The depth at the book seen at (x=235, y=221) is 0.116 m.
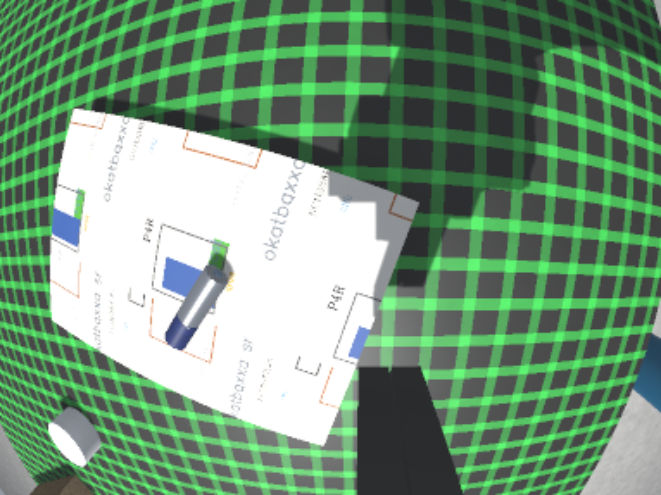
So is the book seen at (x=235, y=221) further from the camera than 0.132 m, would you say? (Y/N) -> N.
